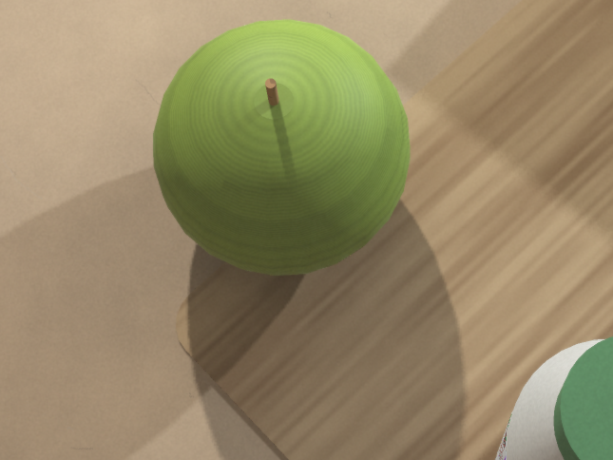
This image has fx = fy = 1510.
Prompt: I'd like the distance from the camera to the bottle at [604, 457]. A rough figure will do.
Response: 28 centimeters

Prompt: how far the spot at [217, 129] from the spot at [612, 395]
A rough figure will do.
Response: 12 centimeters

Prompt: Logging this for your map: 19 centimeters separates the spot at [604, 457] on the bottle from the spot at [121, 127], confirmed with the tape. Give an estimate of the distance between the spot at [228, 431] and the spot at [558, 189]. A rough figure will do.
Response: 11 centimeters

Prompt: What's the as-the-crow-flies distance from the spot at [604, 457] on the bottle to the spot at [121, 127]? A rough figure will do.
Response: 19 centimeters

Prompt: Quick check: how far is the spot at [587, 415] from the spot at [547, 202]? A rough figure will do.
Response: 13 centimeters

